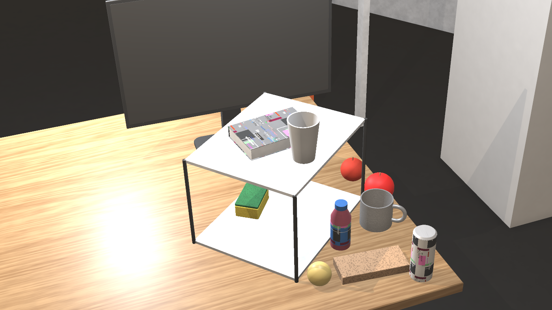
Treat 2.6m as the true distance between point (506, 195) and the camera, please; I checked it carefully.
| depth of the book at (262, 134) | 1.46m |
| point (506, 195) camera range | 2.6m |
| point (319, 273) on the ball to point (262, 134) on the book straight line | 0.29m |
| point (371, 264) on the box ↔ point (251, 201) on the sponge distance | 0.3m |
